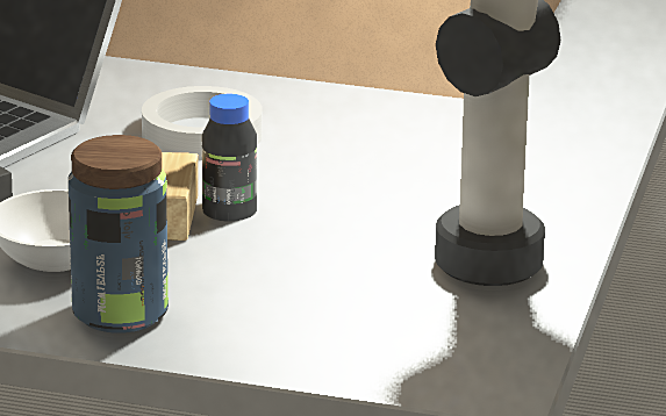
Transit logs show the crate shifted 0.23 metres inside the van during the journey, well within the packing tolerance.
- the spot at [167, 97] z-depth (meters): 2.16
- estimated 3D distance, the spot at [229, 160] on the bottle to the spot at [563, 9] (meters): 0.56
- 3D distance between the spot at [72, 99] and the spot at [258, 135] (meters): 0.16
